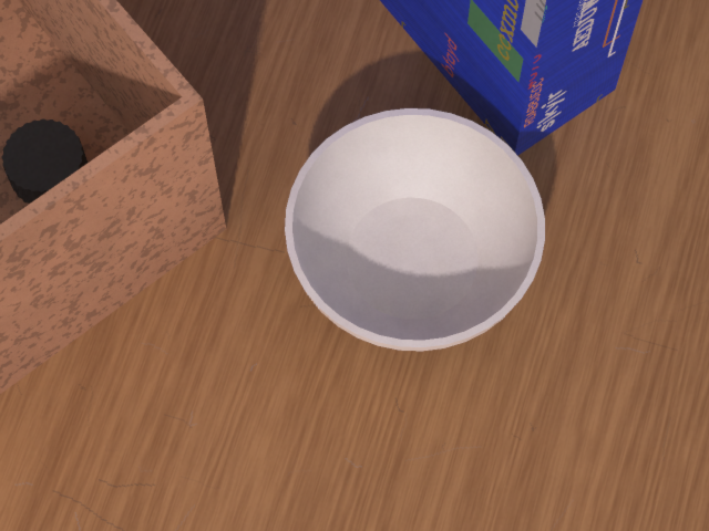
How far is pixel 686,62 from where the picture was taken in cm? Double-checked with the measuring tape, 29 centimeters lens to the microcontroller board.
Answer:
around 74.4 cm
